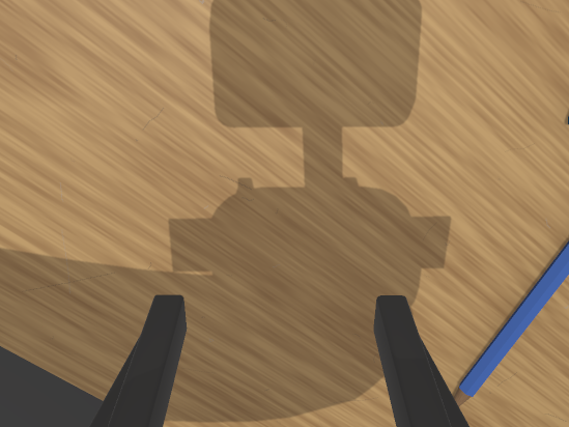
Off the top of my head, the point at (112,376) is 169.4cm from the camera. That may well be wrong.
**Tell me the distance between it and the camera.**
About 25.1cm

